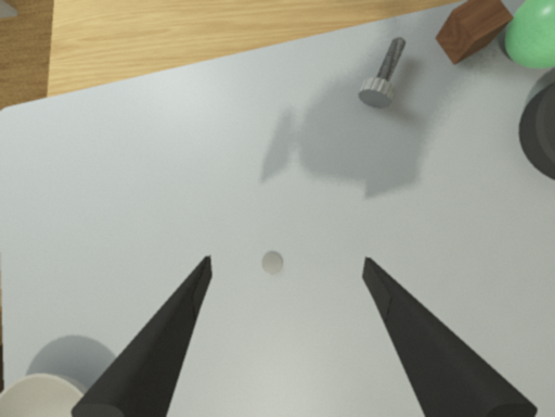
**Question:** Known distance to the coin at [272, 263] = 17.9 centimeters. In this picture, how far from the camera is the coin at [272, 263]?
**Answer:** 17.9 centimeters

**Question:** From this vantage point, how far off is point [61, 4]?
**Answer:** around 22.7 centimeters

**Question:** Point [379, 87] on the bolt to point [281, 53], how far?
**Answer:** around 8.1 centimeters

